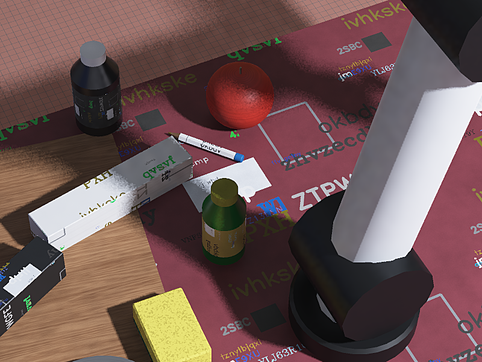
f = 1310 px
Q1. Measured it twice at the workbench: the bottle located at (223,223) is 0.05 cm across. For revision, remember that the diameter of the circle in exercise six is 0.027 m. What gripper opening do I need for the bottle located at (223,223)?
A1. It looks closer to 0.05 m, so I'd double-check that 0.05 cm.

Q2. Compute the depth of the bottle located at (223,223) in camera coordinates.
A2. 1.43 m

